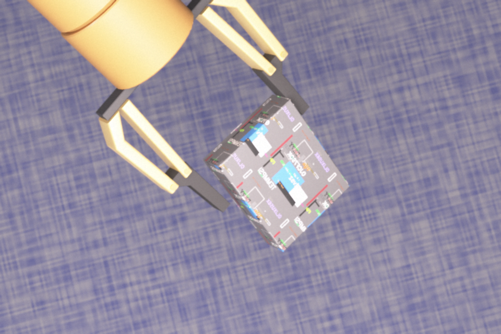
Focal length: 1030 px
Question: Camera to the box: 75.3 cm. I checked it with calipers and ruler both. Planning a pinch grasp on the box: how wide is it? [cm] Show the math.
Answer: Depth = 75.3 cm (your figure)
Edge pixels: (237, 204), (319, 141)
Size in pixels = √((319 - 237)² + (204 - 141)²) = 103 px
True size = depth × size in pixels / focal length = 75.3 × 103 / 1030 = 7.5 cm
